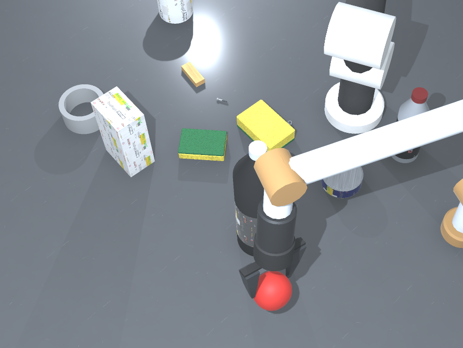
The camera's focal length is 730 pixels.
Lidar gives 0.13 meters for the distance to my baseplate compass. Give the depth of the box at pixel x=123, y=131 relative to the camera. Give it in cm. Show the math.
True span ≈ 18.4 cm
Edges: (110, 89), (138, 171)
Span in the image = sqrt((138 - 110)^2 + (171 - 89)^2) = 87 px
Depth = focal length * true span / span in the image = 730 * 18.4 / 87 = 154.4 cm
